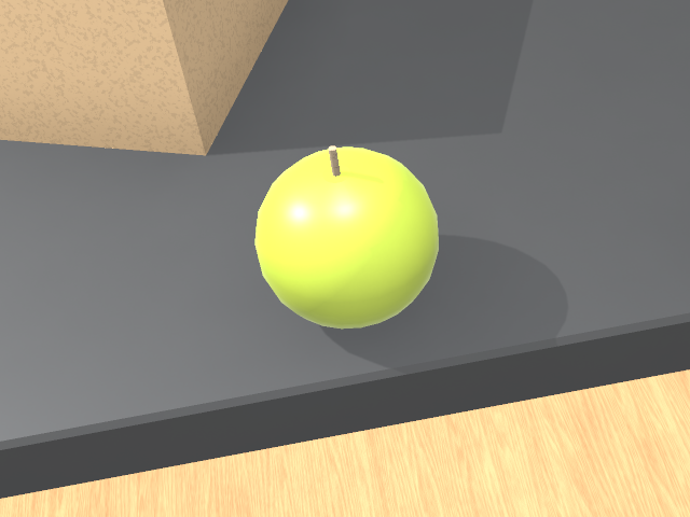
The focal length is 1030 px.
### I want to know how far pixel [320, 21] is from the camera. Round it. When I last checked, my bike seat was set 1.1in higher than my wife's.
19in

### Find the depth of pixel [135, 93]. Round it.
16in

